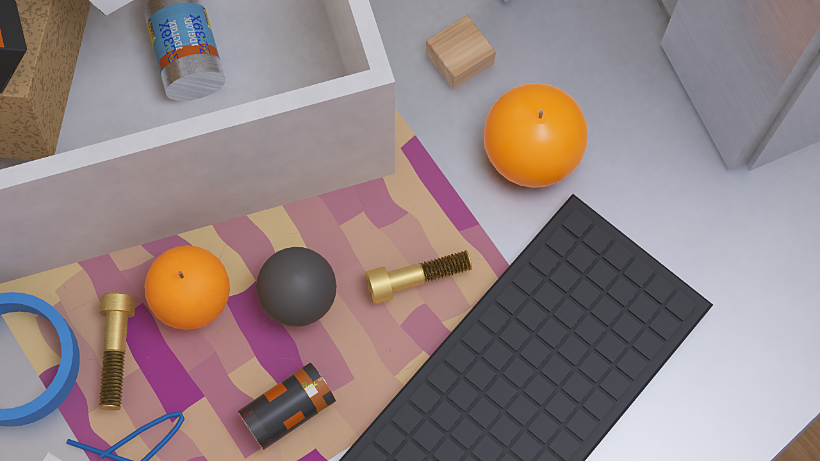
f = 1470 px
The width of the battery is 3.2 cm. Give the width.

3.2 cm.

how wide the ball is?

5.5 cm.

